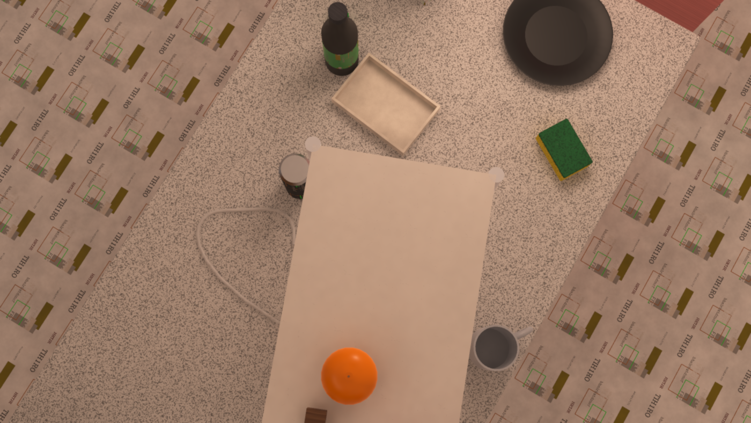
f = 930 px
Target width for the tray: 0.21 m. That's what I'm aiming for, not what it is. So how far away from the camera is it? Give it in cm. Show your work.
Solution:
True size ~ 16.1 cm
Edge pixels: (349, 76), (421, 131)
Size in the image = sqrt((421 - 349)**2 + (131 - 76)**2) = 91 px
Distance from the camera = focal length * true size / size in the image = 930 * 16.1 / 91 = 164.5 cm
